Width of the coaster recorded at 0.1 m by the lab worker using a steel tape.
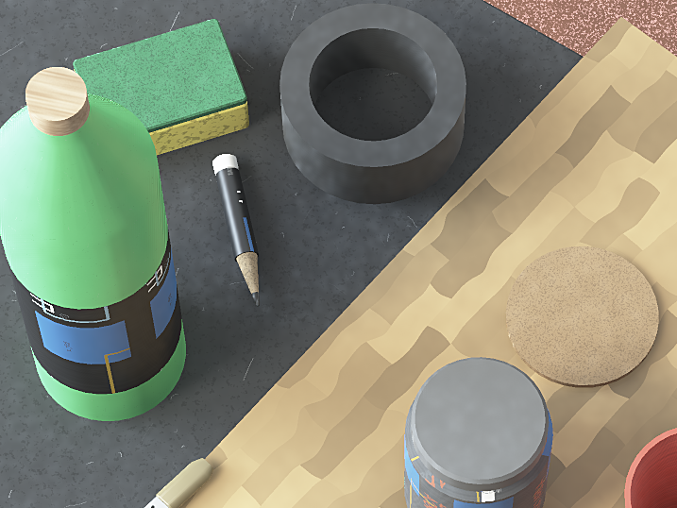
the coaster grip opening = 0.1 m
